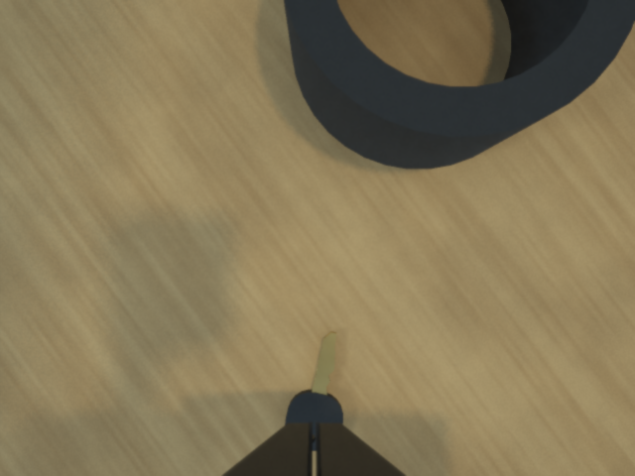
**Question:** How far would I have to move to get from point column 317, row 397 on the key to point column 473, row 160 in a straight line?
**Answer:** roughly 11.4 centimetres

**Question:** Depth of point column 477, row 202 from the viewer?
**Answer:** roughly 15.4 centimetres

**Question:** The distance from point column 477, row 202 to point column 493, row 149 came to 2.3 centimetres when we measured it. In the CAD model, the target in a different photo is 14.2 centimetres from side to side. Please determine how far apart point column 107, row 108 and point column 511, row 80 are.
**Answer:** roughly 15 centimetres

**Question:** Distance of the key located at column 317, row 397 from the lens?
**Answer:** roughly 15.1 centimetres

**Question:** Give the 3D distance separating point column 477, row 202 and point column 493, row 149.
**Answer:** 2.3 centimetres

